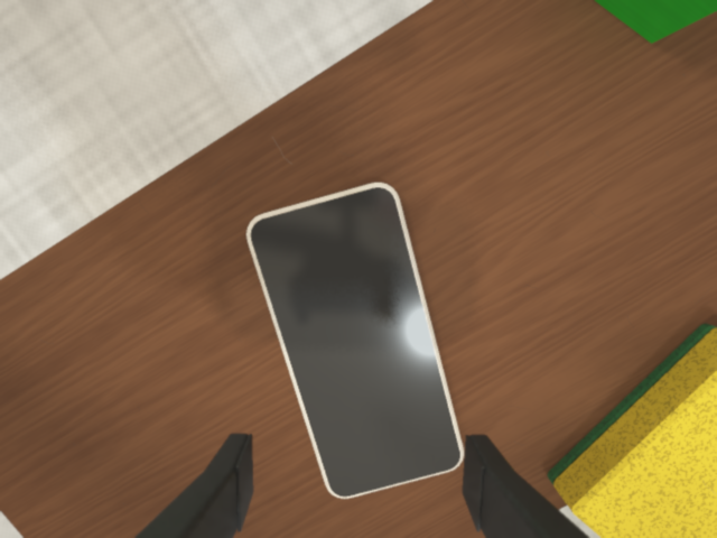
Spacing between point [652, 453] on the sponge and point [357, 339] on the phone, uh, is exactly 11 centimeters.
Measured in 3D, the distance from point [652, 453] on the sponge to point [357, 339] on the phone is 11 centimeters.
